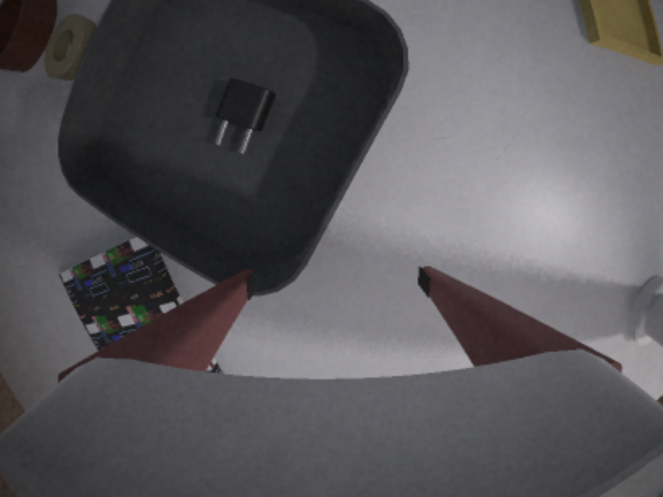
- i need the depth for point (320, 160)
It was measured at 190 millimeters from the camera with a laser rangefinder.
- 190 millimeters
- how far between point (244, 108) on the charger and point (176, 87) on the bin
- approx. 66 millimeters
